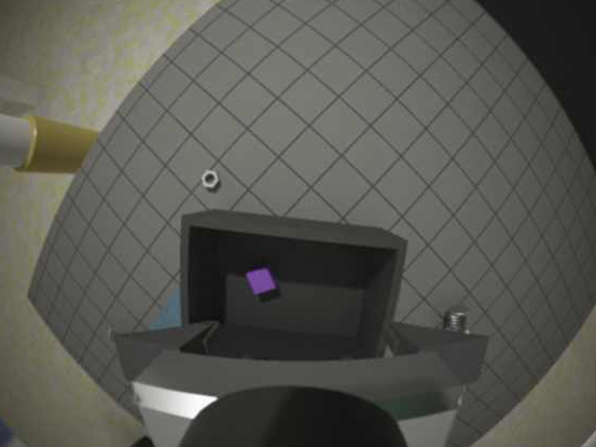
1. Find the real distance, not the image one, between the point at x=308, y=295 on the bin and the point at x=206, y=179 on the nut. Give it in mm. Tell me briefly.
About 159 millimetres.
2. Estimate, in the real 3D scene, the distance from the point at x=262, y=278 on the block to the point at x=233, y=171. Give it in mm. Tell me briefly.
They're about 110 millimetres apart.
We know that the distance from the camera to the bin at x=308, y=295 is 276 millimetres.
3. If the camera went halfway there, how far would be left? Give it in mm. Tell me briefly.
That comes to 138 millimetres.
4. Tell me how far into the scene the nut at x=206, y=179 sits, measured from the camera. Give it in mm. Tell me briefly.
267 millimetres from the camera.
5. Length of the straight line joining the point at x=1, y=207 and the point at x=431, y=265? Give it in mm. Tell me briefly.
Straight line: 2165 millimetres.
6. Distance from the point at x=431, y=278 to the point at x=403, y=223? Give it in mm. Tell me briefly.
72 millimetres
